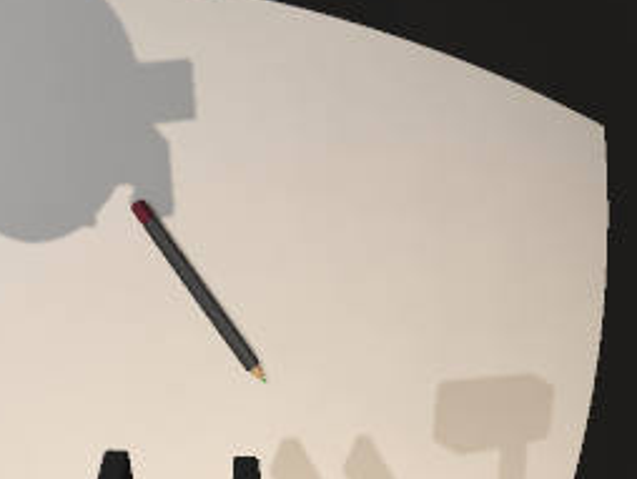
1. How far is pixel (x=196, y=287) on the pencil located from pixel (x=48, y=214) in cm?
approx 8.4cm
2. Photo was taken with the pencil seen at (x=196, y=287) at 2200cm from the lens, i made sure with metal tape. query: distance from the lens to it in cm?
That 2200cm doesn't fit this picture. I'd estimate 23.2cm.
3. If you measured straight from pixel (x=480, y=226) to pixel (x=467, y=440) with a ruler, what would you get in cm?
About 14cm, straight-line.
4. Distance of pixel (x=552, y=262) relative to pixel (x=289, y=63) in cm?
It comes to 23.3cm.
